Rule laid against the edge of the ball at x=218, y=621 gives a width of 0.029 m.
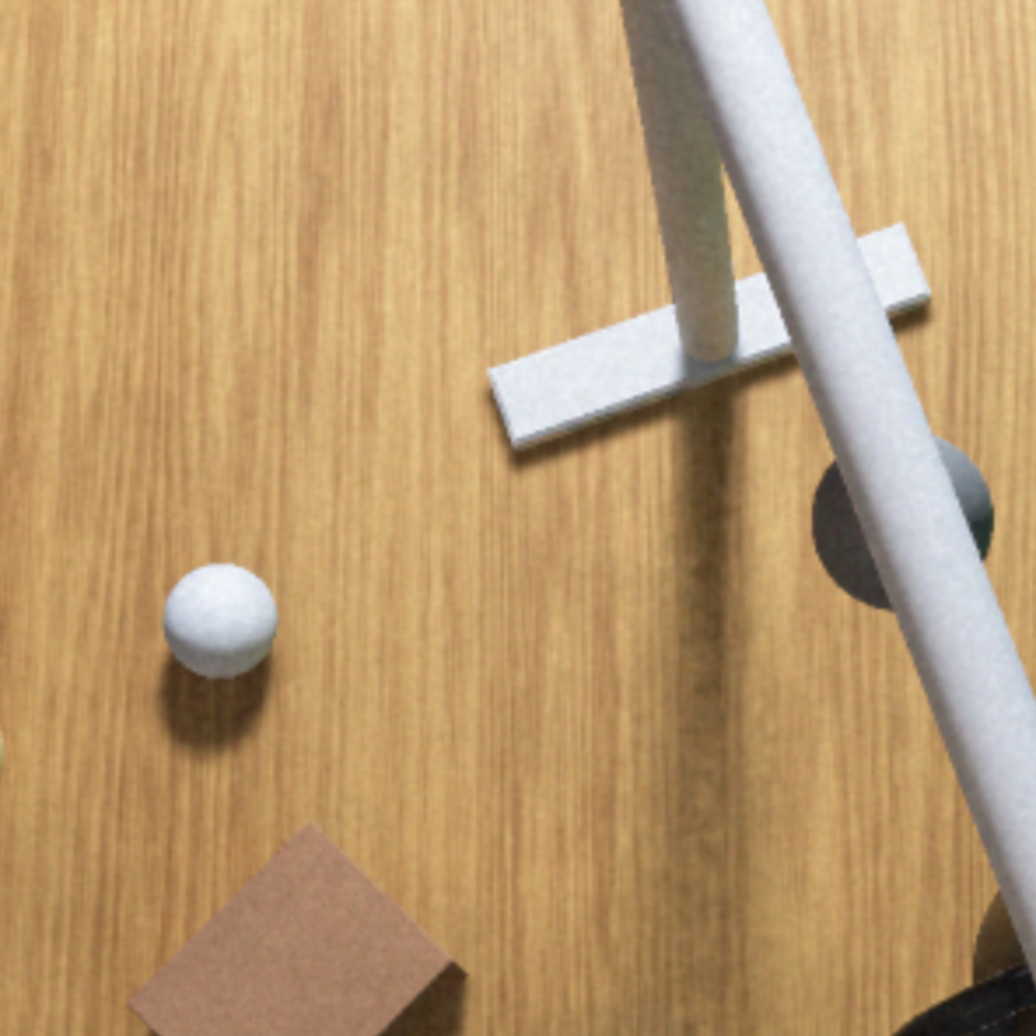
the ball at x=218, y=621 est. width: 0.029 m
